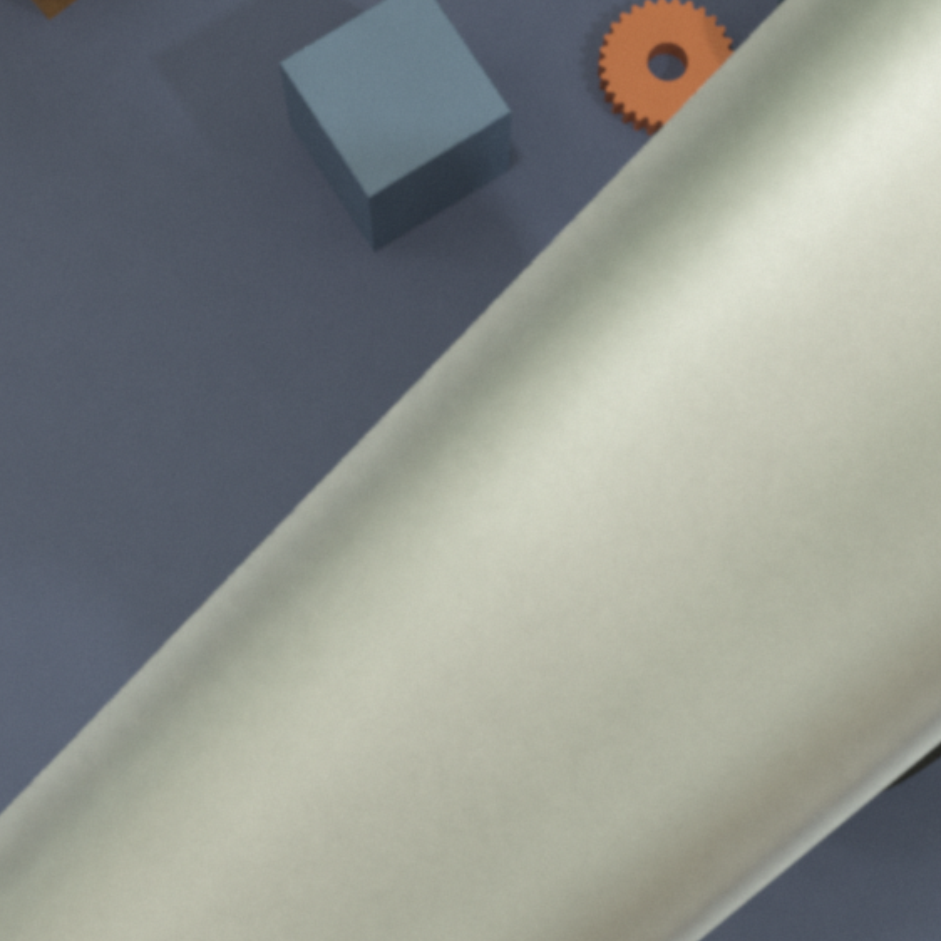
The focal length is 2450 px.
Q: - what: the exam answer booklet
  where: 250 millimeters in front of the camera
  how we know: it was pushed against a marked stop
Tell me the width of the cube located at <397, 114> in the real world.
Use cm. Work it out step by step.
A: Distance from the camera ≈ 62.2 cm
Edges: (317, 163), (480, 63)
Apparent span = √((480 - 317)² + (163 - 63)²) = 191 px
Physical span = distance from the camera · apparent span / focal length = 62.2 · 191 / 2450 = 4.8 cm
